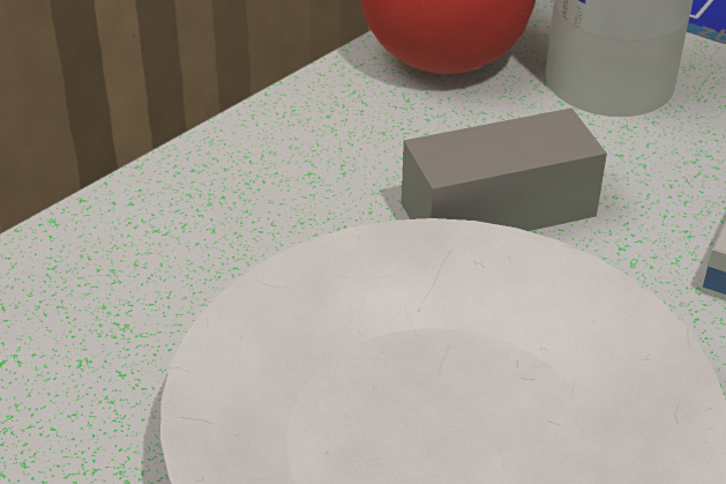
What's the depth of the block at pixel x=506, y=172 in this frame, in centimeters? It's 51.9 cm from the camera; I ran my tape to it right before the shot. 51.9 cm.
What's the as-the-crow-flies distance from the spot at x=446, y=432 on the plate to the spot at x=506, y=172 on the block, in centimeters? 11.4 cm.
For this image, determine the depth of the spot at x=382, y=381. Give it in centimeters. 47.4 cm.
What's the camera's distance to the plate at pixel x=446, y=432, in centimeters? 45.6 cm.
